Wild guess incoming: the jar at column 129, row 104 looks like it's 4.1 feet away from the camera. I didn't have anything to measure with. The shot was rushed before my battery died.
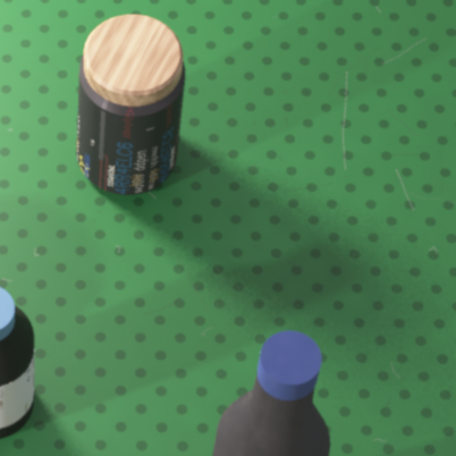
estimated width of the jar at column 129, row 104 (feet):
0.2
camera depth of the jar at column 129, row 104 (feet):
4.4
